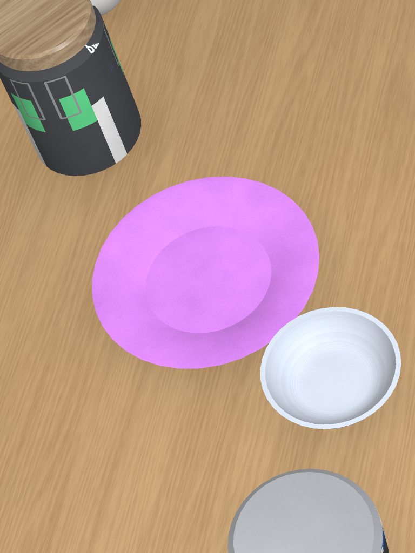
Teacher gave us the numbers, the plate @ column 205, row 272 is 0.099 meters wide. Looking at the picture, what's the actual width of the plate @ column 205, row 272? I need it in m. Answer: 0.099
